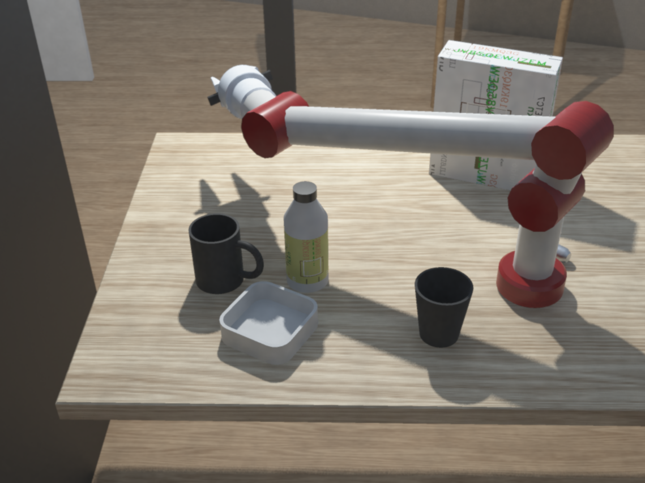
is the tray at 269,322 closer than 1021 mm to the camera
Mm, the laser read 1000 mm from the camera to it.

yep

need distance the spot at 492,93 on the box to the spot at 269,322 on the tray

454 mm

